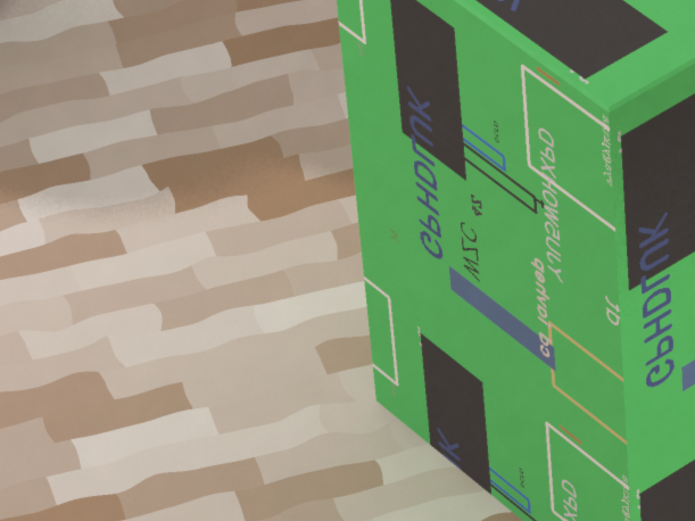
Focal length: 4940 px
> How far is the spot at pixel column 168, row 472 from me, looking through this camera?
125.2 cm.
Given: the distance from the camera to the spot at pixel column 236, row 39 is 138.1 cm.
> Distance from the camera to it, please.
138.1 cm.
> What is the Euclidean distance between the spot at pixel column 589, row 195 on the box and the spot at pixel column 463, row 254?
7.2 cm.
